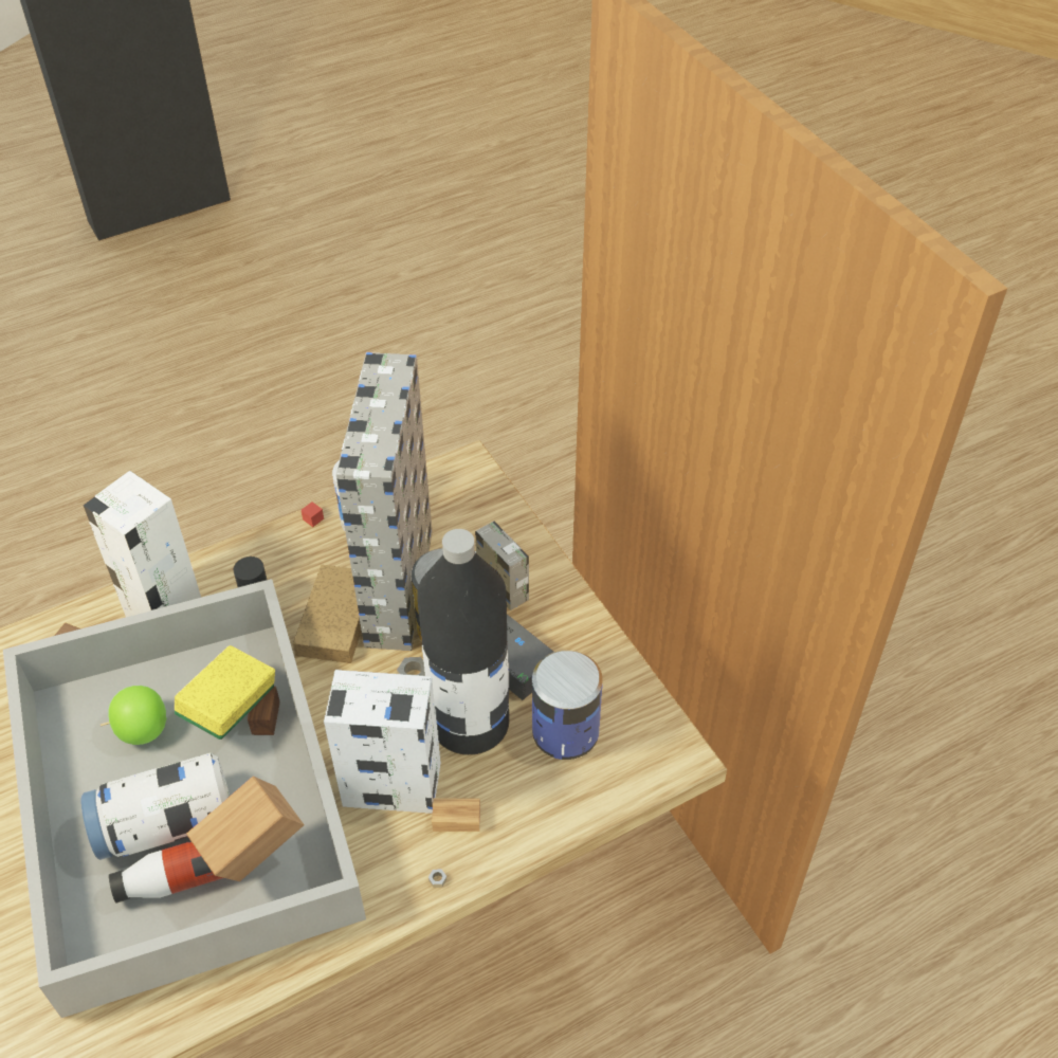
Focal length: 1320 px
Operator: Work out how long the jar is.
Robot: about 0.14 m
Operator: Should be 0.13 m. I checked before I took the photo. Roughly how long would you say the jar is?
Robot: 0.13 m
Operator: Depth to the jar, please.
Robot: about 1.22 m
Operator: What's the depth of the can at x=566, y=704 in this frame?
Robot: about 1.26 m
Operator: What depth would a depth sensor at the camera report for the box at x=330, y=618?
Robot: about 1.42 m
